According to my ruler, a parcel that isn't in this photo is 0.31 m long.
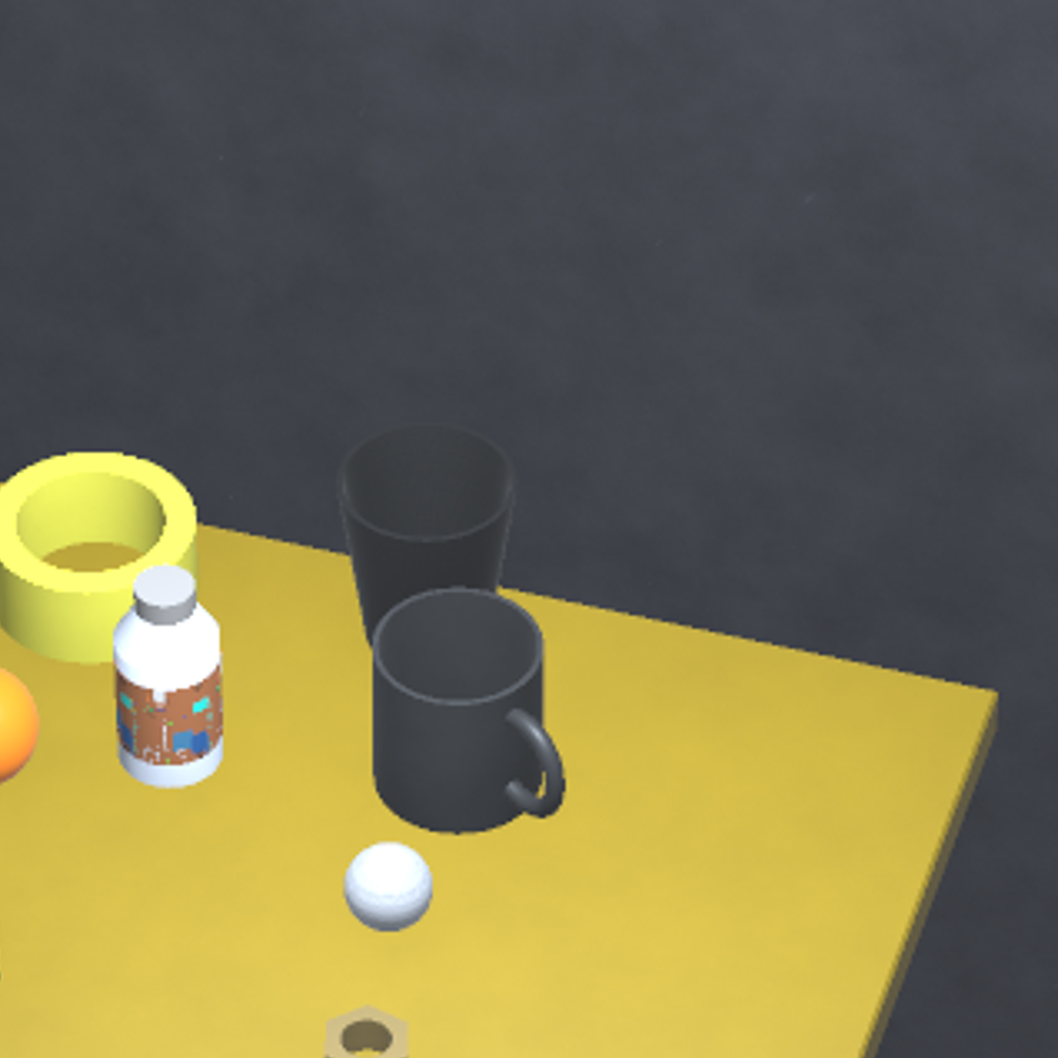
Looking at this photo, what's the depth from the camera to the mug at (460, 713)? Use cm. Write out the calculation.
True span ≈ 11.9 cm
Edges: (469, 590), (469, 833)
Span in pixels = 833 - 590 = 243 px
Focal length ≈ 6730 px
Distance = focal length · true span / span in pixels = 6730 · 11.9 / 243 = 329.6 cm
